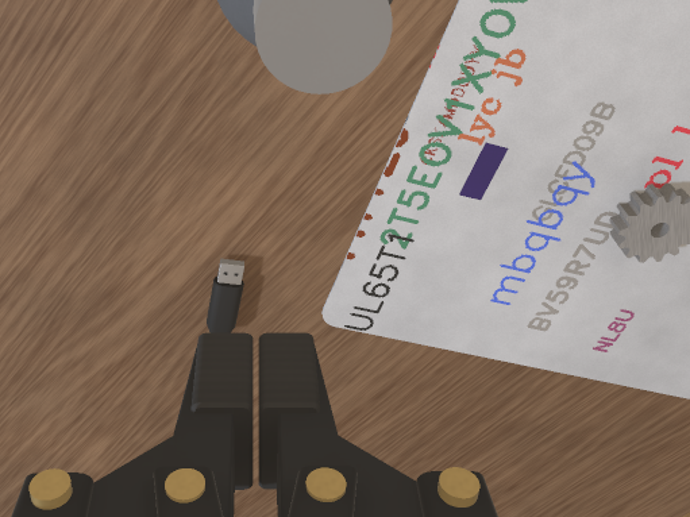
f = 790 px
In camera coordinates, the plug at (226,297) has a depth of 39.1 cm.
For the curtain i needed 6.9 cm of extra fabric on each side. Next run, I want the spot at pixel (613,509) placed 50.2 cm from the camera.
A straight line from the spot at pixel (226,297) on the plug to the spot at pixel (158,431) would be 11.7 cm long.
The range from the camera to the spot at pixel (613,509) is 55.1 cm.
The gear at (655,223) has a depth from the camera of 39.1 cm.
